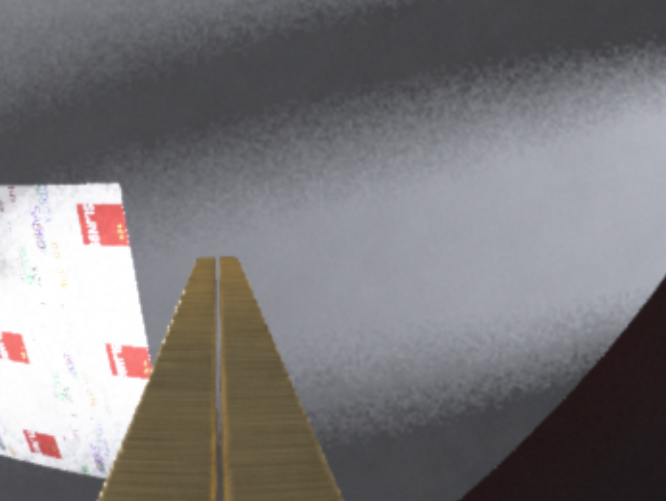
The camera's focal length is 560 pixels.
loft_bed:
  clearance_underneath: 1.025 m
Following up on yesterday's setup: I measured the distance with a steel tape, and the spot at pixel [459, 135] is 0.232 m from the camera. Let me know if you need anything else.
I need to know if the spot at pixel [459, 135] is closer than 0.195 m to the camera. no
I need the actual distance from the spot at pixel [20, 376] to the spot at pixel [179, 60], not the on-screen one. It comes to 0.226 m.
